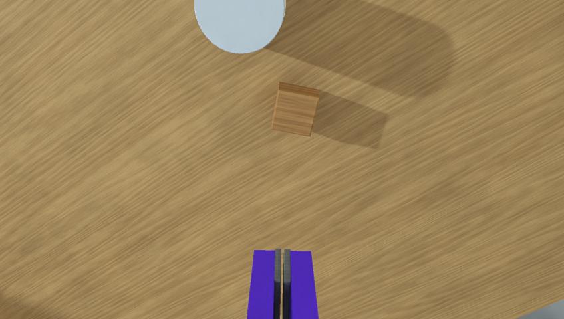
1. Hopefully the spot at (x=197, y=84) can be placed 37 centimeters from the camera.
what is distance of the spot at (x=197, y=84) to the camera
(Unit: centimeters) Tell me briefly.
Close to 30.6 cm.
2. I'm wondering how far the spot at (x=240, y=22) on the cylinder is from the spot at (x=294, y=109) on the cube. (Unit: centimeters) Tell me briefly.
approx 7.7 cm
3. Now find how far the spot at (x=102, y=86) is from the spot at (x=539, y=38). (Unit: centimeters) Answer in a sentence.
I'd say 33.5 cm.
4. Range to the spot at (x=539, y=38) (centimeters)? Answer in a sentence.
Its depth is about 28.6 cm.
